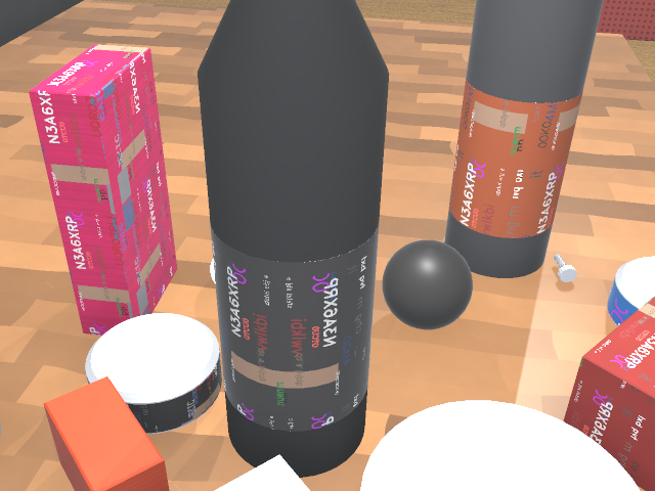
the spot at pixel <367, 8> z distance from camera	3690 millimetres
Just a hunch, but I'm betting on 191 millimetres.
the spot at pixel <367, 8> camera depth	3690 millimetres
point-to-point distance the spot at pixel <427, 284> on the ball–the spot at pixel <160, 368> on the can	188 millimetres
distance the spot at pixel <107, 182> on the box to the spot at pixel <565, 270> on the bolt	365 millimetres
